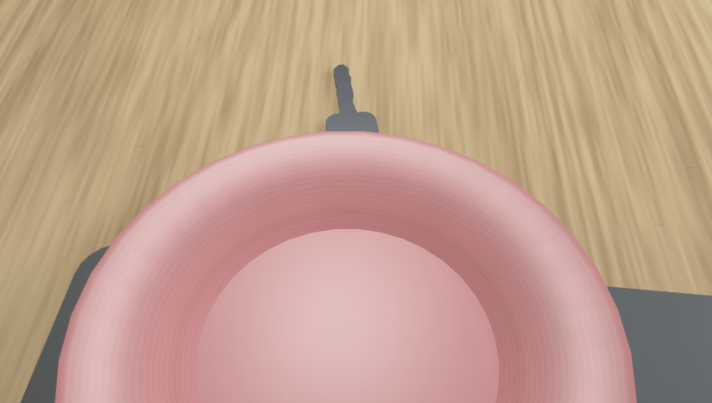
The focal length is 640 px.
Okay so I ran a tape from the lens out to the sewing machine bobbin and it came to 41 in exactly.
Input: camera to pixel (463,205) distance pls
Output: Its depth is about 9.4 in.
